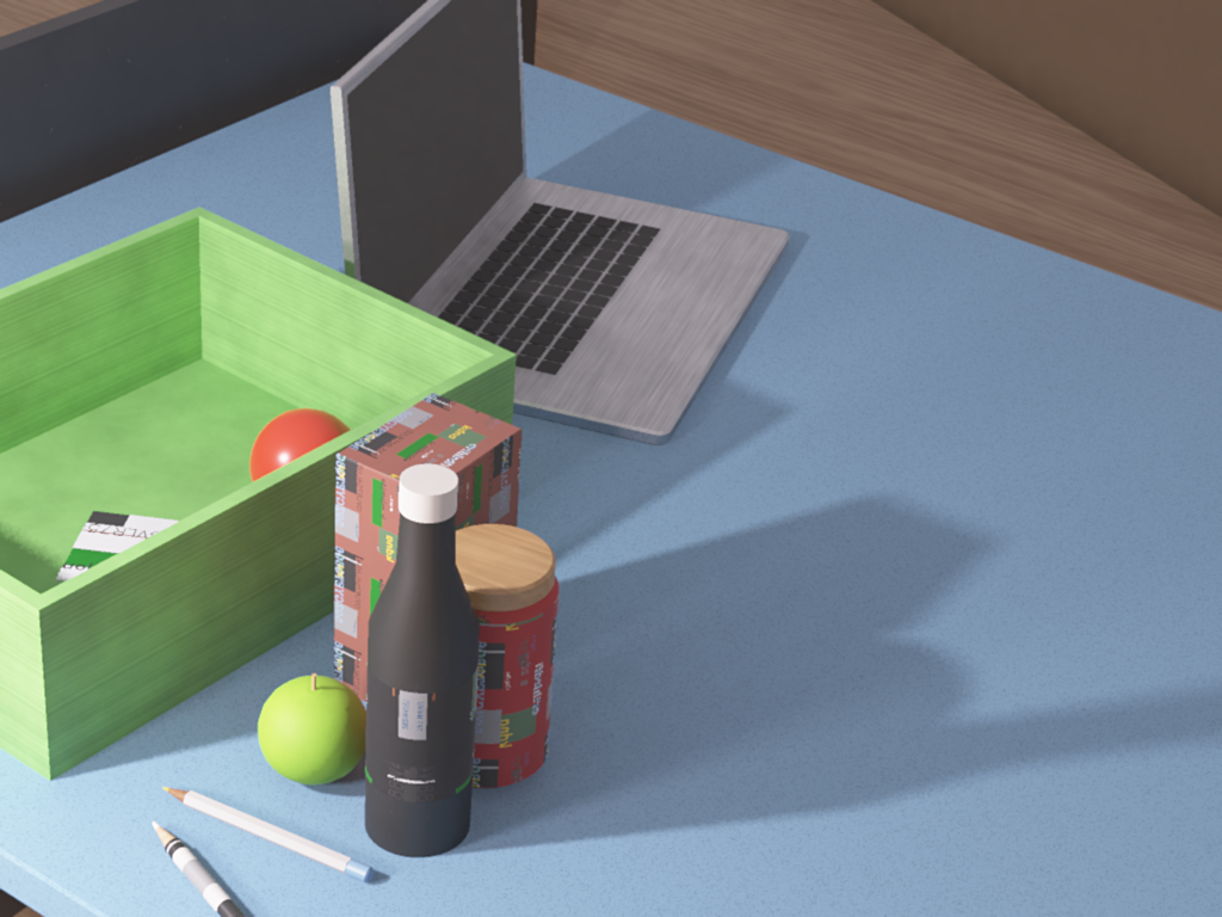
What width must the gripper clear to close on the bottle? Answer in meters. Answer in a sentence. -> I'd say 0.06m.
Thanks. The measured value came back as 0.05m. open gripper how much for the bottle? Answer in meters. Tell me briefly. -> 0.05m, as you mentioned.
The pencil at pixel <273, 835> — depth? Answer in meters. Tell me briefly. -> 1.16m from the camera.
